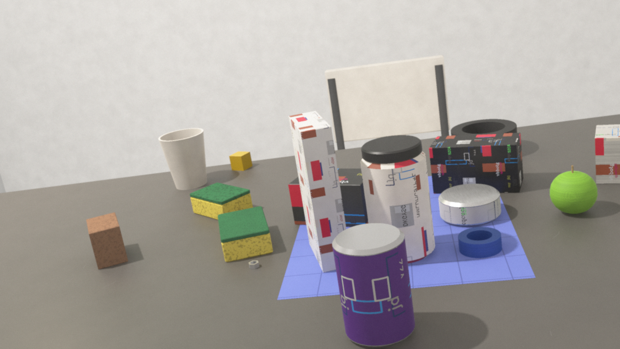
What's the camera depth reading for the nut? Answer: about 94.1 centimeters
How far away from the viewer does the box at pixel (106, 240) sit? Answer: about 101.6 centimeters
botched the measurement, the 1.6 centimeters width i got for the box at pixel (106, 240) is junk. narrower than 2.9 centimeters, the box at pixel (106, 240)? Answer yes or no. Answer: no
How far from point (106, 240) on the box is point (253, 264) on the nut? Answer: about 23.3 centimeters
